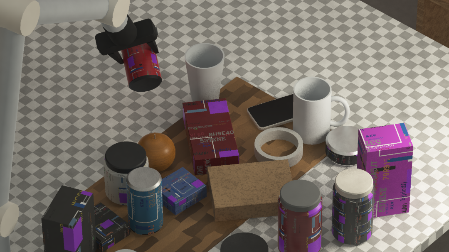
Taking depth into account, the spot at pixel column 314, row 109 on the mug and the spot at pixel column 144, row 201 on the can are 0.41 m apart.
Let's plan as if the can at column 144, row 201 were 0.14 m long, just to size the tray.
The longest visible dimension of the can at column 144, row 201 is 0.13 m.
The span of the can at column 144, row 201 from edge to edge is 0.06 m.
